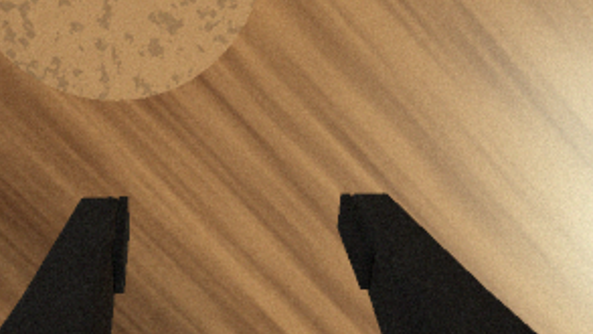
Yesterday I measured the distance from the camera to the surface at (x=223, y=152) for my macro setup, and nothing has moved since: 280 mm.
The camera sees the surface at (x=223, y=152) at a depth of 280 mm.
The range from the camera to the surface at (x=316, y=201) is 291 mm.
